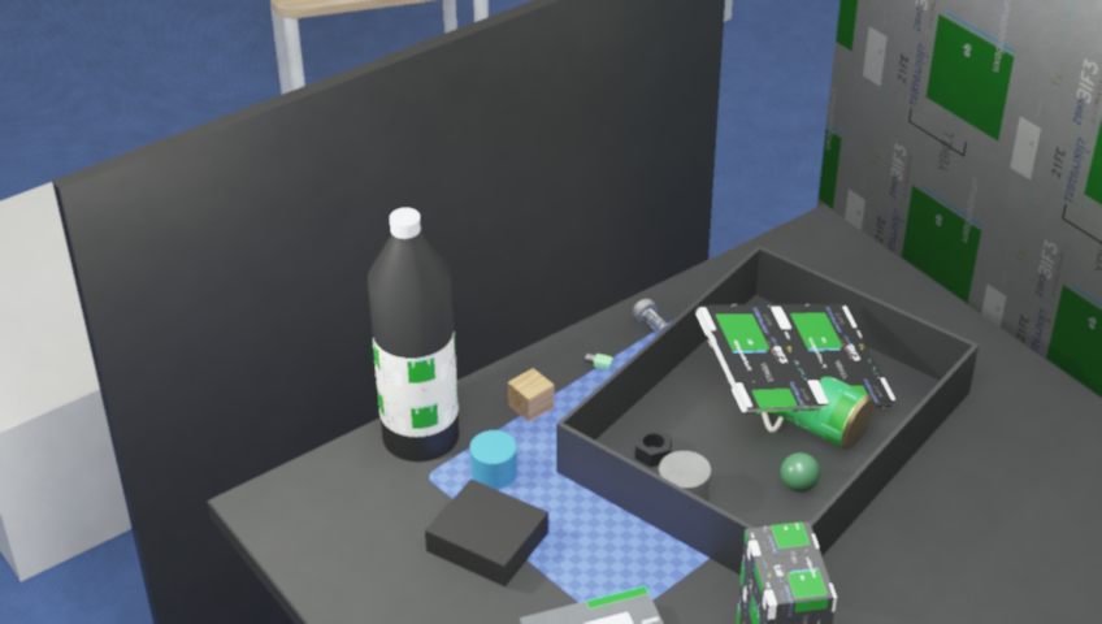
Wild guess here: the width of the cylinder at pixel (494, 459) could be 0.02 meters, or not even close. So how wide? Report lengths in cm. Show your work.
Distance from the camera ≈ 194.3 cm
Edges: (471, 459), (516, 459)
Size in pixels = 516 − 471 = 45 px
Focal length ≈ 1780 px
True size = distance from the camera × size in pixels ÷ focal length = 194.3 × 45 ÷ 1780 = 4.9 cm
